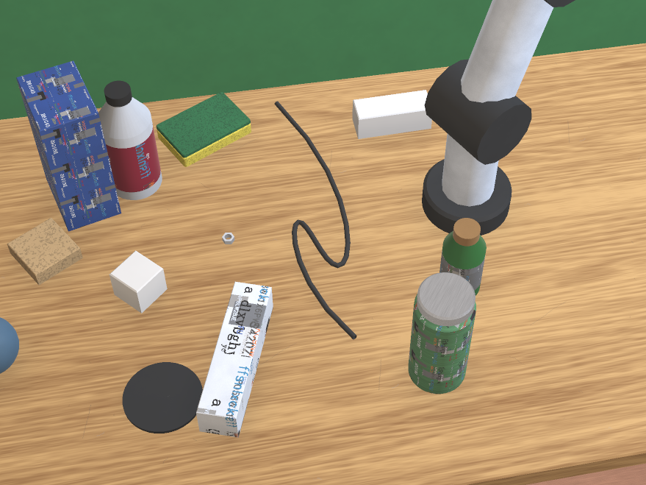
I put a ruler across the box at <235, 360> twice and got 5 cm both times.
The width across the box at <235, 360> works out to 5 cm.
